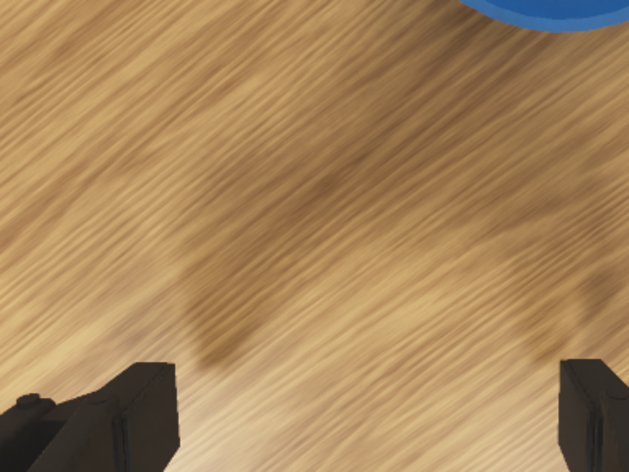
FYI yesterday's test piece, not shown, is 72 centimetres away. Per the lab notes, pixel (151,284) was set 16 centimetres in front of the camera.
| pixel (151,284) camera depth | 16 centimetres |
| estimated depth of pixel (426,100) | 14 centimetres |
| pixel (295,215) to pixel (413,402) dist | 5 centimetres |
